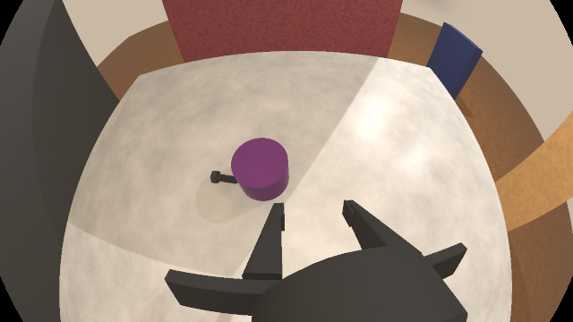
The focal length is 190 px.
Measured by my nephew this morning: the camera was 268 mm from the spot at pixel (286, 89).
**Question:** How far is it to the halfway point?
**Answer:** 134 mm

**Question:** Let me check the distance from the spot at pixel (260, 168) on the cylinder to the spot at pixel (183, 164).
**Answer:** Approx. 111 mm

